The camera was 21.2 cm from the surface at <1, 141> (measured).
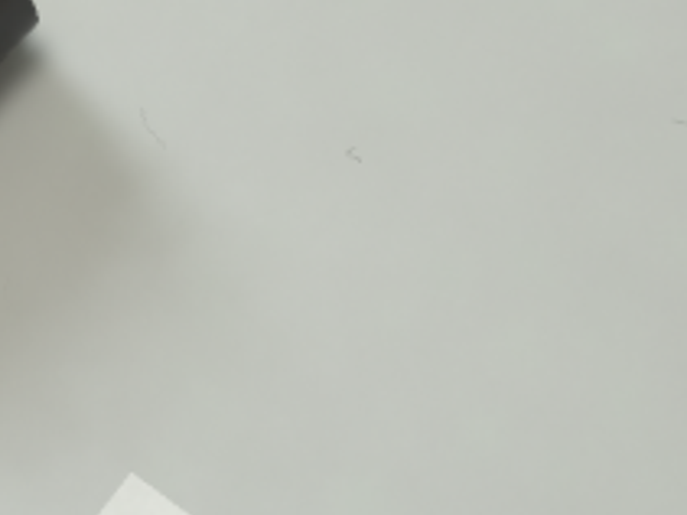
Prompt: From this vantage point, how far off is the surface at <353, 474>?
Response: roughly 19.3 cm

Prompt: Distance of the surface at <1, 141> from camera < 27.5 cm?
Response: yep

